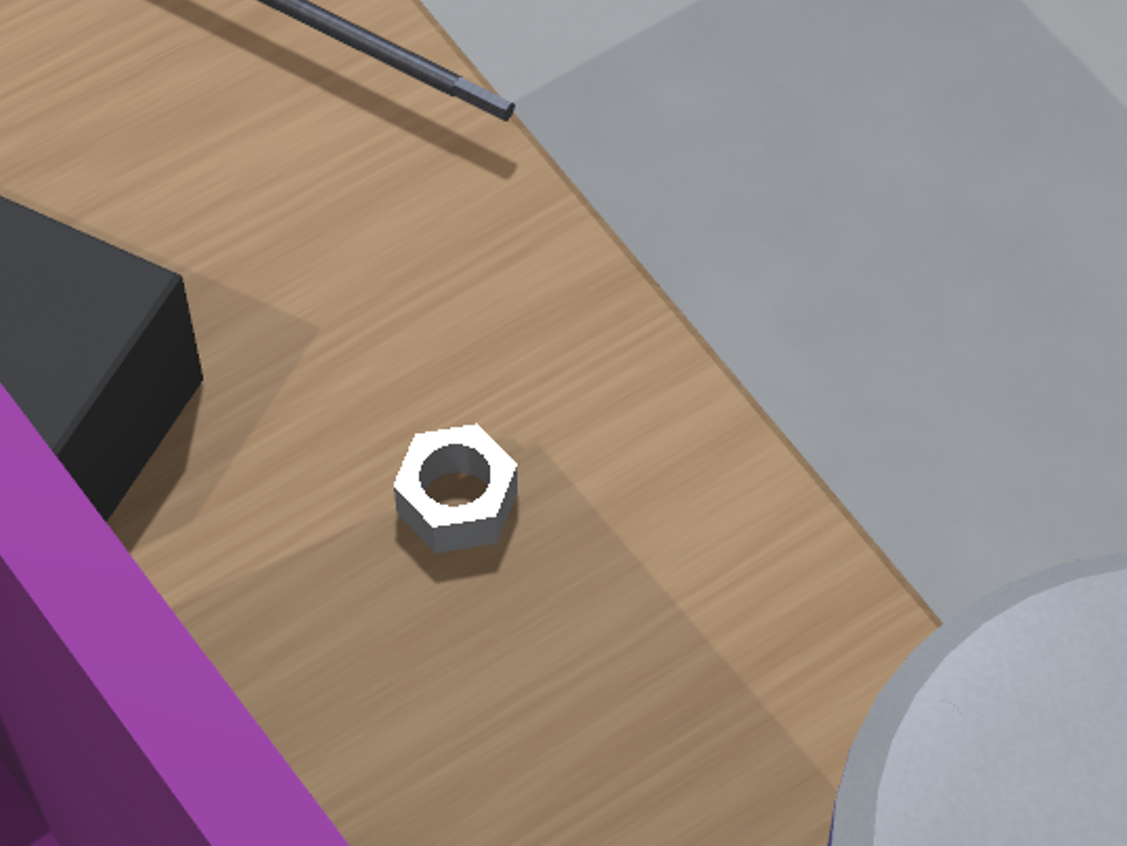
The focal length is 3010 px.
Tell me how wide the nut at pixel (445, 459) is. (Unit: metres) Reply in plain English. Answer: The width across the nut at pixel (445, 459) works out to 0.018 m.
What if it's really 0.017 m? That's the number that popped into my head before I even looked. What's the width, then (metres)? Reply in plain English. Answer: The width across the nut at pixel (445, 459) works out to 0.018 m.
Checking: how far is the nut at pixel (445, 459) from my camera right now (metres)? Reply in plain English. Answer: Measured from the camera, the nut at pixel (445, 459) is 0.452 m away.
